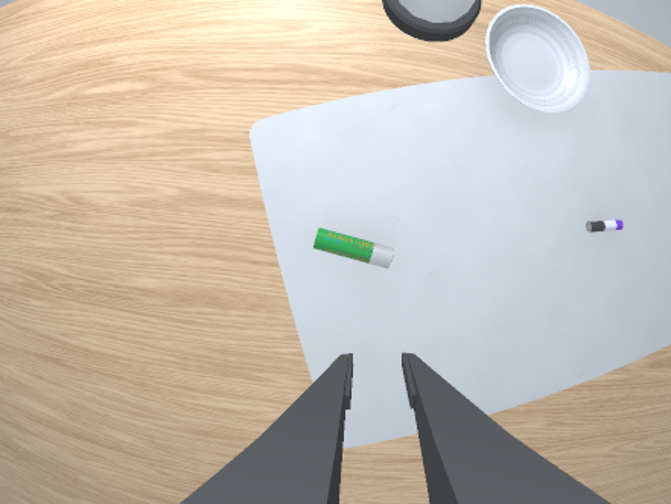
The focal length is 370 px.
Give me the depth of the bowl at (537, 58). 28.6 centimeters.
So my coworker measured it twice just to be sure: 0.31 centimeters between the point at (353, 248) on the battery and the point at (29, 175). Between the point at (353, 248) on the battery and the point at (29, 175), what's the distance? I think there's been a mix-up: it looks like 38.3 centimeters, not 0.31 centimeters.
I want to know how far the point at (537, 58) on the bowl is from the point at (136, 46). 39.5 centimeters.
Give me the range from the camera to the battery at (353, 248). 30.4 centimeters.
